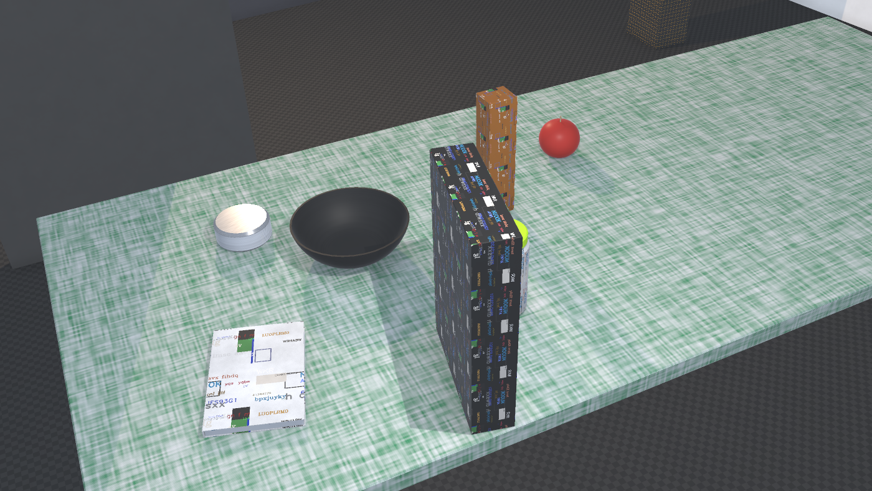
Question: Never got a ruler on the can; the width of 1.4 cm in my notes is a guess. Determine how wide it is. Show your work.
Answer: Distance ≈ 128.6 cm
Edges: (215, 234), (269, 221)
Size in the image = √((269 − 215)² + (234 − 221)²) = 56 px
Focal length ≈ 860 px
Actual size = distance × size in the image / focal length = 128.6 × 56 / 860 = 8.4 cm
